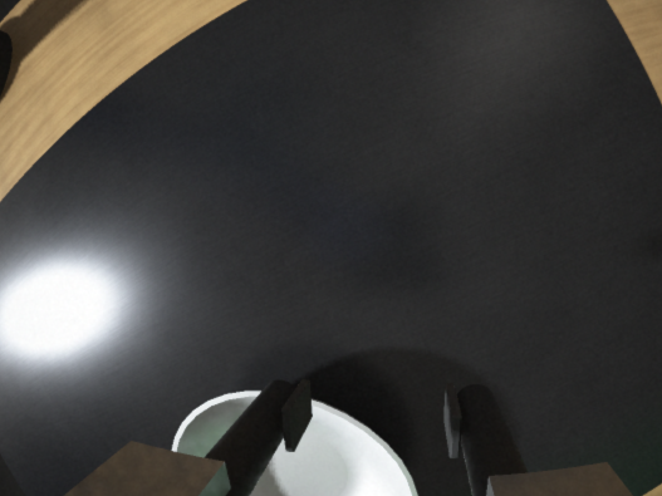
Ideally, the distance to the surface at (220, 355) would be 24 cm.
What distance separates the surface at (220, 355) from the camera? Roughly 23 cm.
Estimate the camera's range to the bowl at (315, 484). Roughly 22.3 cm.
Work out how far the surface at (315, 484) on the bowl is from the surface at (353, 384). Roughly 7.6 cm.
